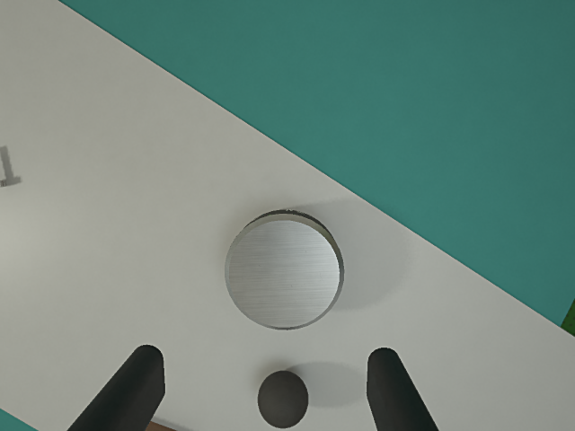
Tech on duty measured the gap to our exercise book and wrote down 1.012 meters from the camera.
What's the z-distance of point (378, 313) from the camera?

0.273 meters.

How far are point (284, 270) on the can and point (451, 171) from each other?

0.148 meters.

